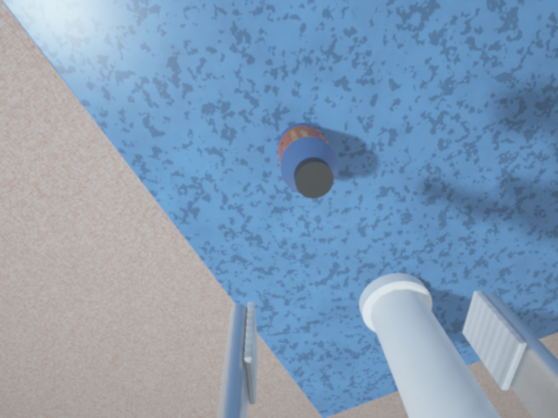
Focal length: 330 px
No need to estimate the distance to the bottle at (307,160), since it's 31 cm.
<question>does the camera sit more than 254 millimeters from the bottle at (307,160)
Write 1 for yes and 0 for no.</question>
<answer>1</answer>
